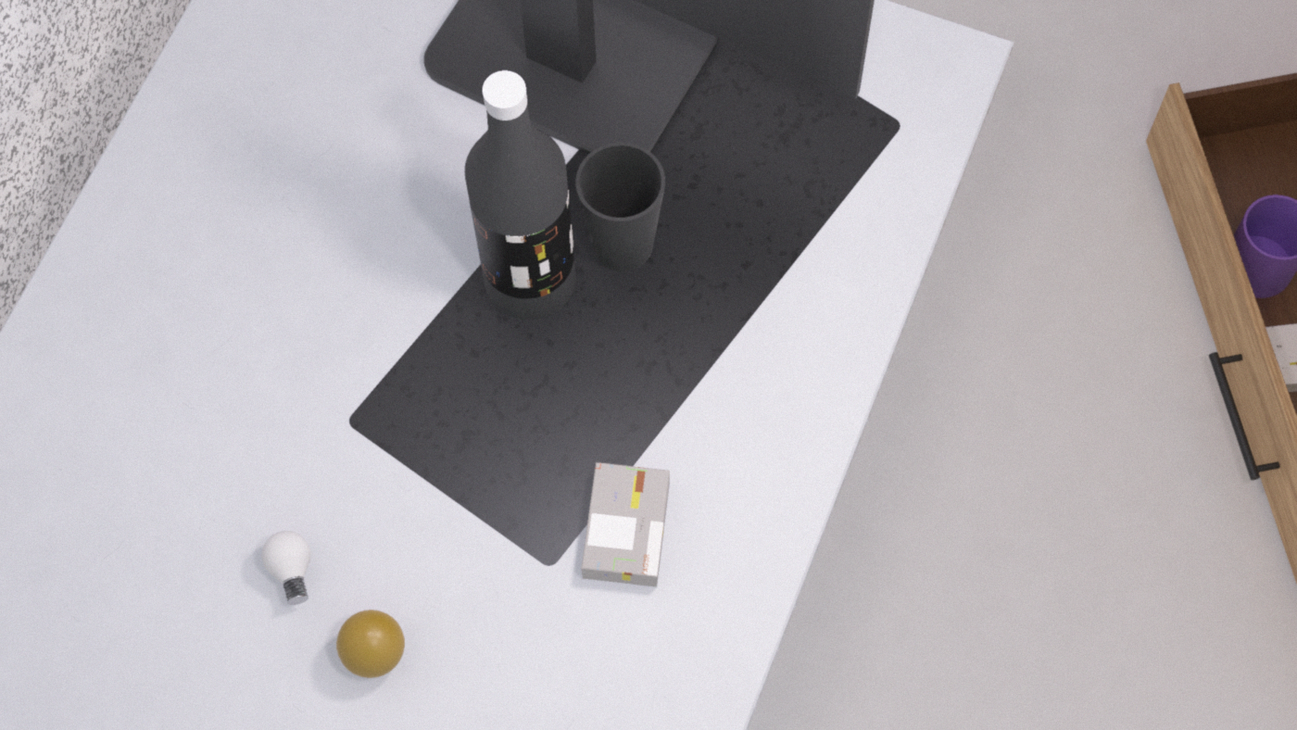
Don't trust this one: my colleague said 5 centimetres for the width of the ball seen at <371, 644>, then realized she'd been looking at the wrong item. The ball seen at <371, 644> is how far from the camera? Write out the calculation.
Physical size ≈ 5.0 cm
Edges: (346, 620), (394, 667)
Size in the image = √((394 - 346)² + (667 - 620)²) = 67 px
Focal length ≈ 2110 px
Distance from the camera = focal length · physical size / size in the image = 2110 · 5.0 / 67 = 157.5 cm
